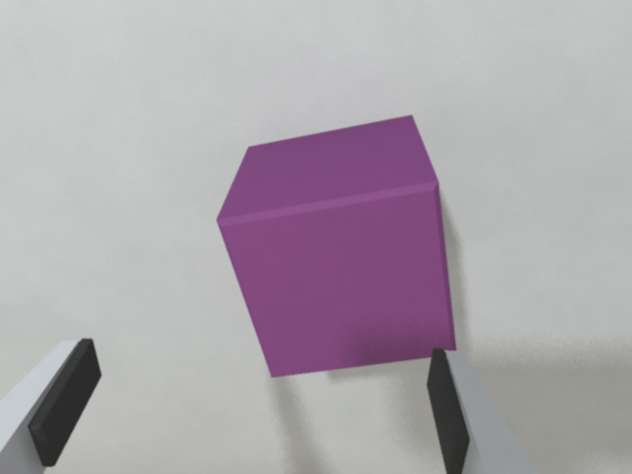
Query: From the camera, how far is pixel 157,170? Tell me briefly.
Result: Roughly 0.168 m.
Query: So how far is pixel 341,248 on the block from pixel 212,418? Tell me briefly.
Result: That's roughly 0.14 m.
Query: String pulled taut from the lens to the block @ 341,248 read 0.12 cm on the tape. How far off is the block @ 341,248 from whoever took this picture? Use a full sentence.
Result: Roughly 0.121 m. The 0.12 cm figure must have the wrong number or unit.
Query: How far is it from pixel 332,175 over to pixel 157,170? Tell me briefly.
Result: 0.069 m or so.
